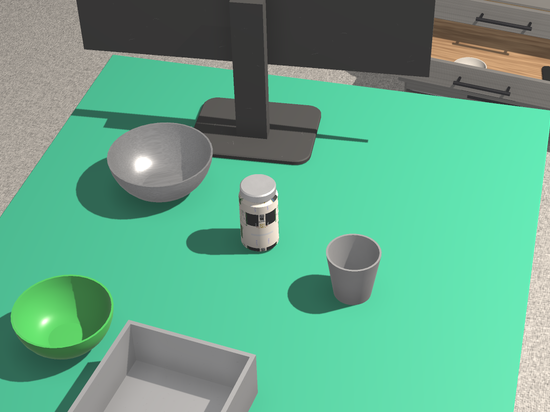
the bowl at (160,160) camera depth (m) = 1.88
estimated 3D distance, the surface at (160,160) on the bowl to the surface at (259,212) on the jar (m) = 0.3
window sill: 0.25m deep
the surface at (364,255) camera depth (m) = 1.64
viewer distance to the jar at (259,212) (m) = 1.66
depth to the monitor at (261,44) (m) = 1.8
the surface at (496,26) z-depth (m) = 3.09
